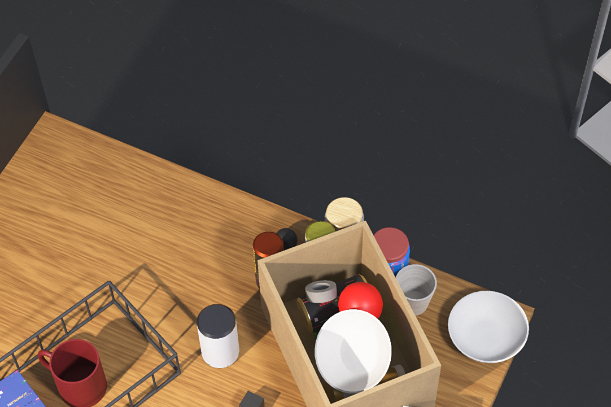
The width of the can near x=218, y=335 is 0.06 m.
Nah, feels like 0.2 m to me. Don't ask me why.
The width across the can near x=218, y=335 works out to 0.06 m.
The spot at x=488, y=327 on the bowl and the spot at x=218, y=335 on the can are 0.49 m apart.
